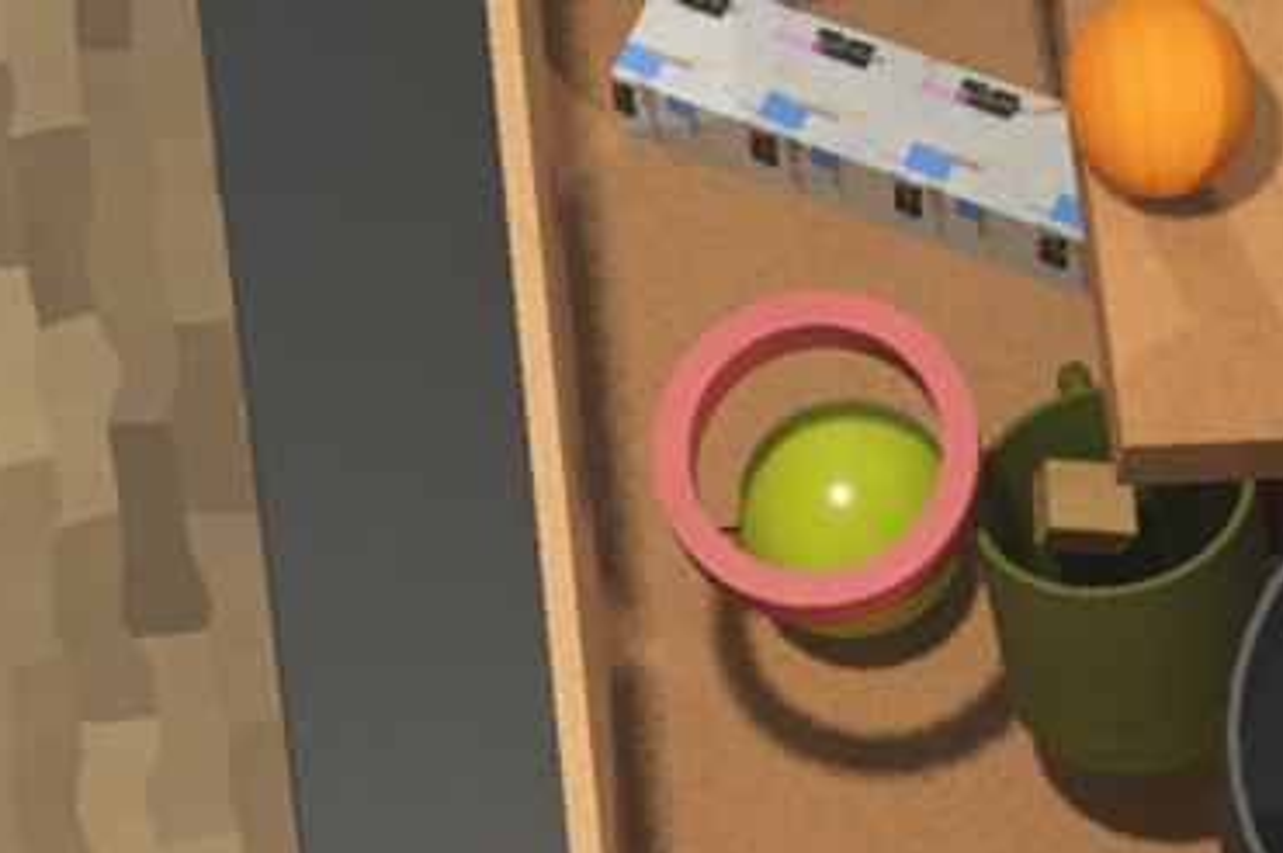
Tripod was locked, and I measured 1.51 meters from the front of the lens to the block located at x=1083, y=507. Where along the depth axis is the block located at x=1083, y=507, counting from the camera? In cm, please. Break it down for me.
Distance = 151.0 cm (your figure)
Answer: 151.0 cm
